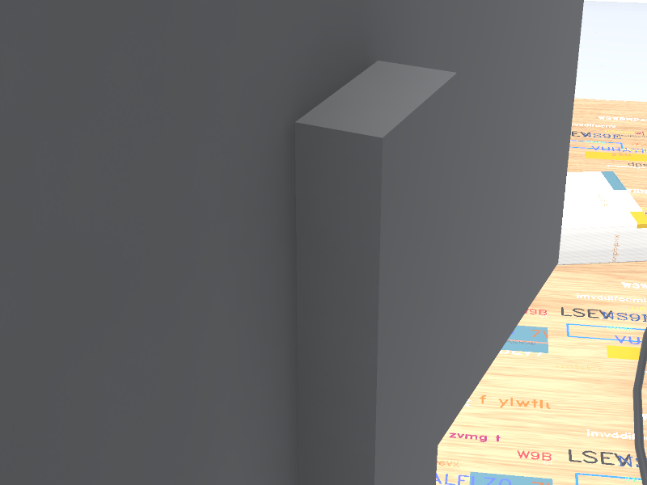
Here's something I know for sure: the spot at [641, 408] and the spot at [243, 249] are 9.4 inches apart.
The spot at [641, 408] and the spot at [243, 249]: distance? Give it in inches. 9.4 inches
